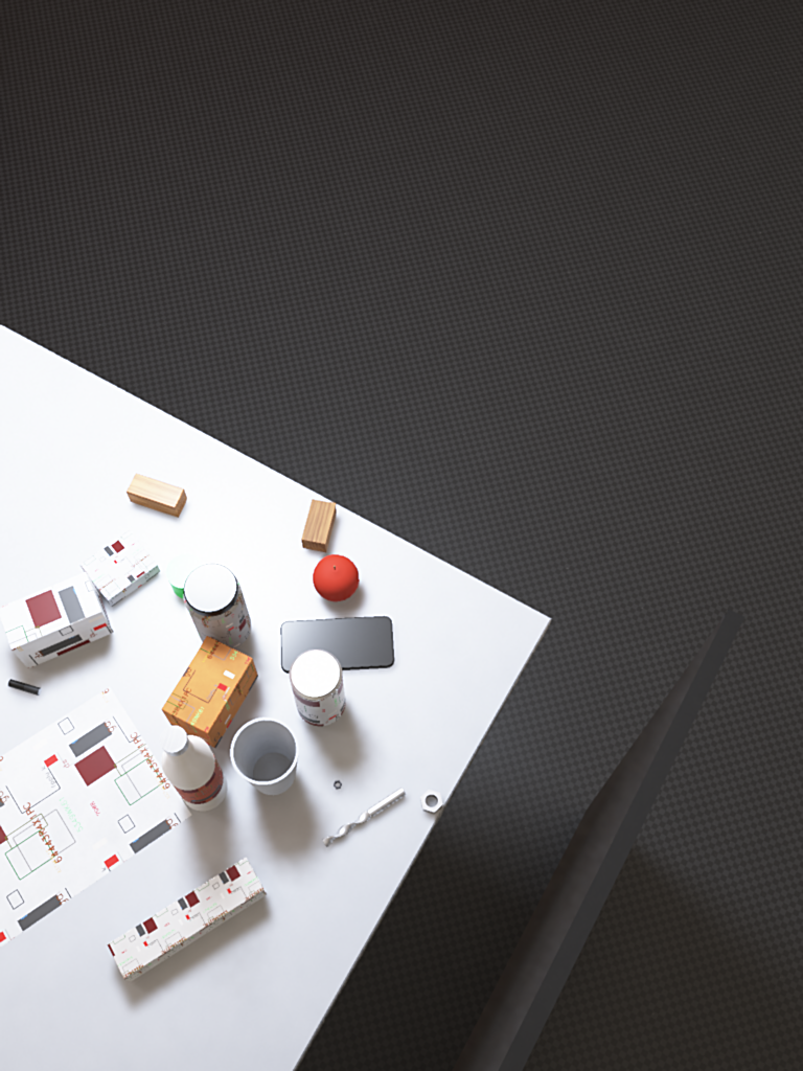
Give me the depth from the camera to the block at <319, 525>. Approximately 1.6 metres.
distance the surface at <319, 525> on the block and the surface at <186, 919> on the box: 0.55 metres or so.
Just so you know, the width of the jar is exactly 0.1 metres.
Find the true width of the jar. 0.1 metres wide.
